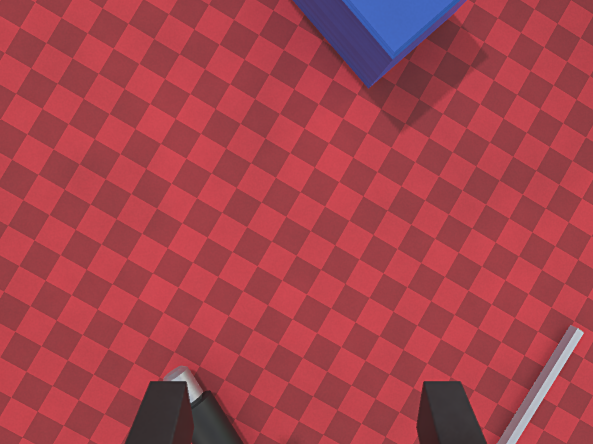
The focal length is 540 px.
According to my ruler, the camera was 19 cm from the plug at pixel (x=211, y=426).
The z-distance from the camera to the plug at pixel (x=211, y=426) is 19 cm.
